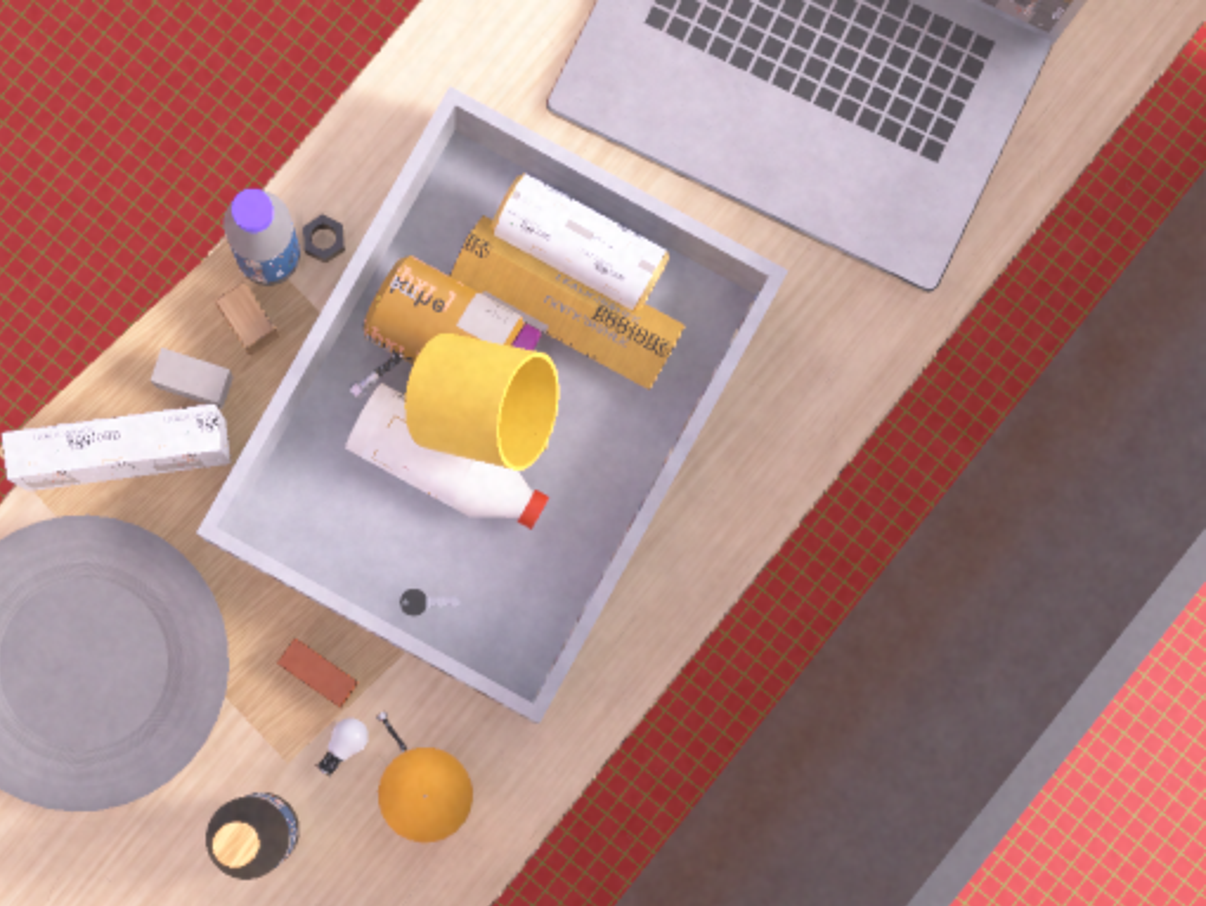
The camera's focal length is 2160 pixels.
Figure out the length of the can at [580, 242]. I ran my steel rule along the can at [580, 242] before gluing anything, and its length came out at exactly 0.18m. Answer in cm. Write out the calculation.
Actual size ≈ 18.0 cm, as given
So the length is 18.0 cm.
